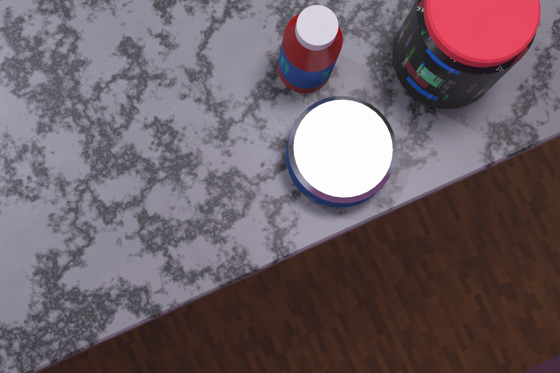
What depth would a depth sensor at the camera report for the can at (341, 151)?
812 millimetres.
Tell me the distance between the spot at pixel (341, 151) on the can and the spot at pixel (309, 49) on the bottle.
93 millimetres.
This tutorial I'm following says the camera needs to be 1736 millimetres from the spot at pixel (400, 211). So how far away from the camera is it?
1630 millimetres.
